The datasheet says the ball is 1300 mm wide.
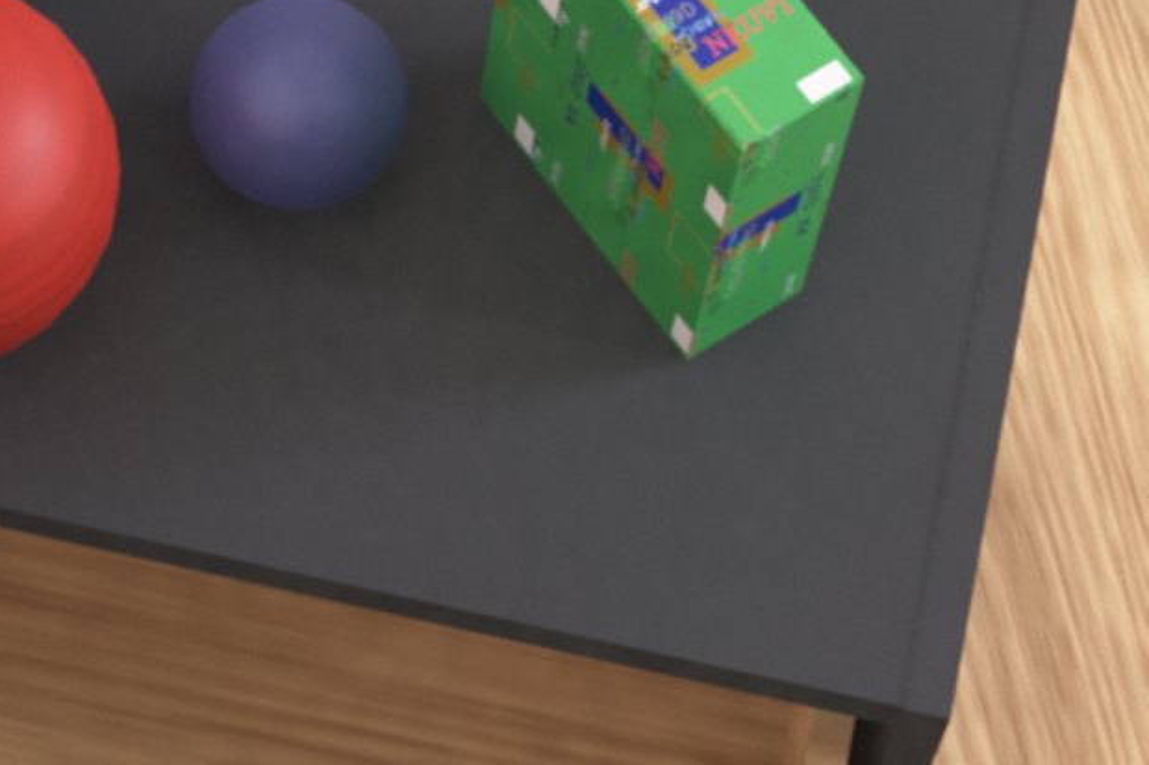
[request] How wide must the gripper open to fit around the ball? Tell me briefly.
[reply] Roughly 42 mm. The 1300 mm figure must have the wrong number or unit.
